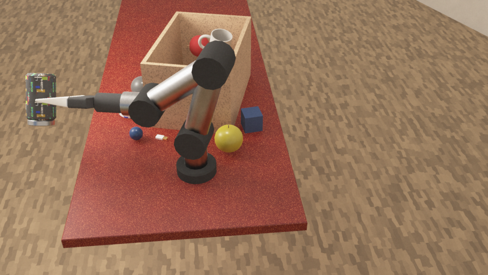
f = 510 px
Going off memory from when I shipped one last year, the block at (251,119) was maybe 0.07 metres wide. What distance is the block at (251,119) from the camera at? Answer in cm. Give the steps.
Actual size ≈ 6.5 cm
Endpoints: (241, 121), (262, 118)
Size in the image = sqrt((262 - 241)^2 + (121 - 118)^2) = 21 px
Depth = focal length * actual size / size in the image = 510 * 6.5 / 21 = 157.9 cm
